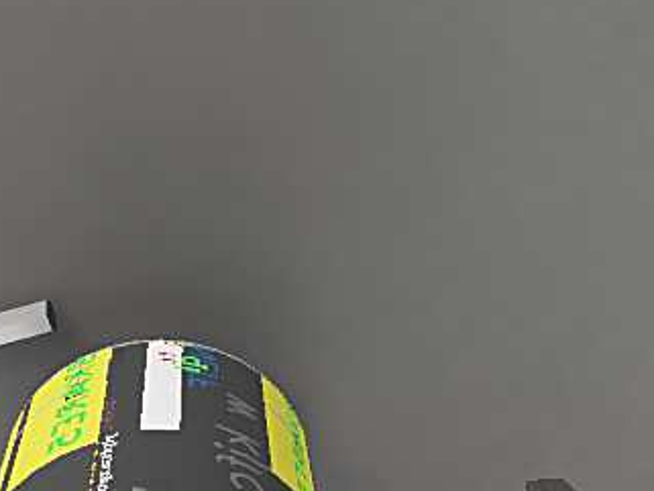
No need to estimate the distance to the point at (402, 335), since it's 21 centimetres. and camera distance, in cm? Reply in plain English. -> In camera coordinates, the point at (402, 335) has a depth of 21 centimetres.
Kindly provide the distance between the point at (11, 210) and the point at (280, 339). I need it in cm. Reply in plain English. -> The point at (11, 210) and the point at (280, 339) are 6.1 centimetres apart.
